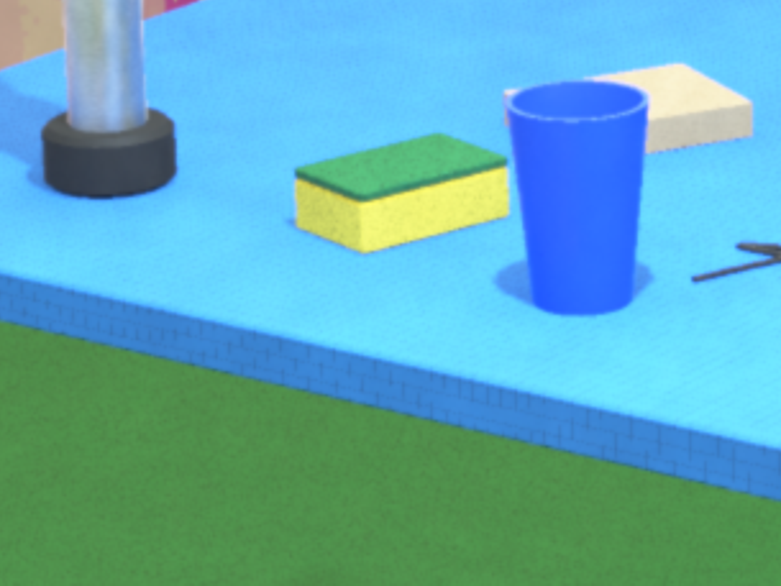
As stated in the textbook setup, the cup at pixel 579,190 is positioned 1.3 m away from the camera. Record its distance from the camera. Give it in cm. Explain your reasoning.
Distance from the camera = 130.0 cm, as given
Answer: 130.0 cm
